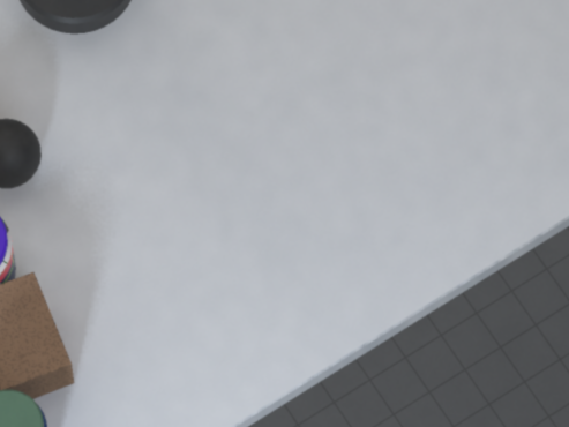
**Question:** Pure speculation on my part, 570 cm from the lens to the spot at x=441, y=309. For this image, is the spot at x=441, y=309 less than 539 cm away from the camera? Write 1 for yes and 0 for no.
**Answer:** 1

